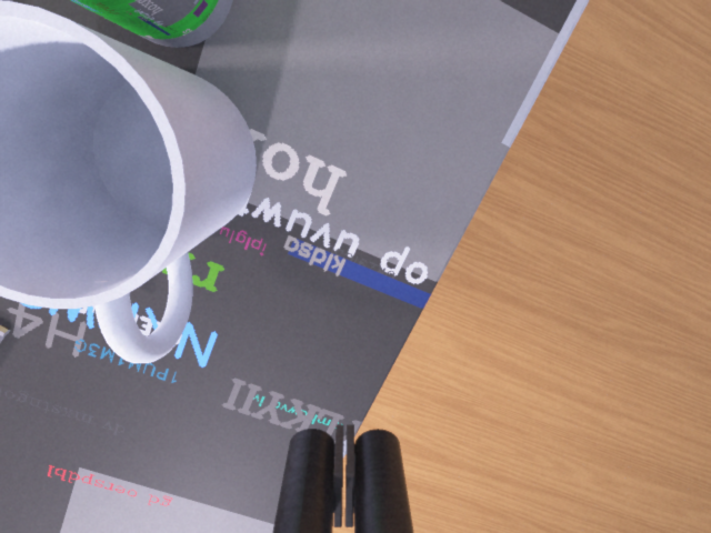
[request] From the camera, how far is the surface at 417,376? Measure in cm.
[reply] 103.6 centimeters
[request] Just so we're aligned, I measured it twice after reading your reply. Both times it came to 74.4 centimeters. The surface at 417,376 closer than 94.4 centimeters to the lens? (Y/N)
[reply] Y
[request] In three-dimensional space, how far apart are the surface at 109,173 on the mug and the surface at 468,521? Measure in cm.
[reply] 99.8 centimeters
